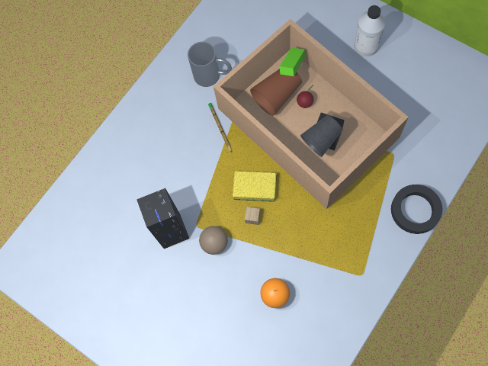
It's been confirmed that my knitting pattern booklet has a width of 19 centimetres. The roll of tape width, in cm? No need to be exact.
Width-wise, the roll of tape comes in at 12 centimetres.

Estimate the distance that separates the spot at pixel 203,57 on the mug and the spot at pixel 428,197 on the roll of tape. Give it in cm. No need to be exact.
The vector from the spot at pixel 203,57 on the mug to the spot at pixel 428,197 on the roll of tape has a length of 66 centimetres.

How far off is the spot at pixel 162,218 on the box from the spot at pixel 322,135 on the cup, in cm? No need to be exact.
Between the spot at pixel 322,135 on the cup and the spot at pixel 162,218 on the box, the distance is 42 centimetres.

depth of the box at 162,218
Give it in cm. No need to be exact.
Measured from the camera, the box at 162,218 is 131 centimetres away.

